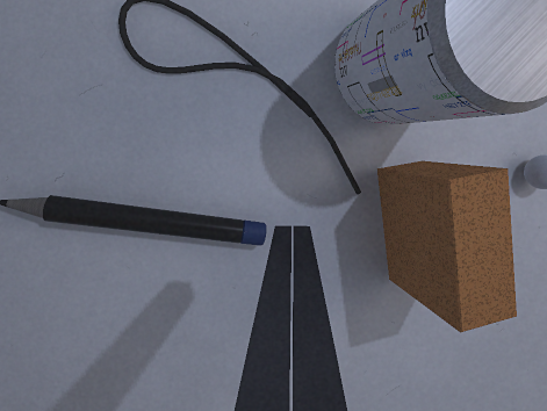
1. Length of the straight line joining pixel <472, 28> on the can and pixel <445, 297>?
133 mm
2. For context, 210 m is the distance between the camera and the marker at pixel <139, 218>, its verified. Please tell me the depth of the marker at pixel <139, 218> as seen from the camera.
It looks closer to 213 mm, so I'd double-check that 210 m.
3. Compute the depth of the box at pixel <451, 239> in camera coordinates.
181 mm
